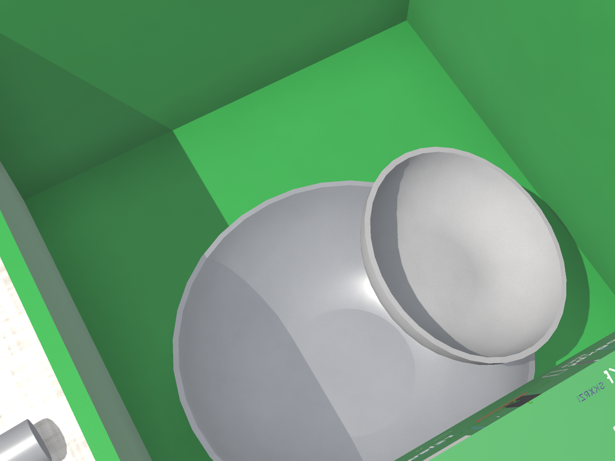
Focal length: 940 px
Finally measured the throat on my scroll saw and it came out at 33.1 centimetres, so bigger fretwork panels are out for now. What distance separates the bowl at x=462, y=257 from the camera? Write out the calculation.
Physical size ≈ 11.7 cm
Opposite edges: (379, 175), (546, 342)
Size in pixels = √((546 − 379)² + (342 − 175)²) = 236 px
Depth = focal length × physical size ÷ size in pixels = 940 × 11.7 ÷ 236 = 46.6 cm
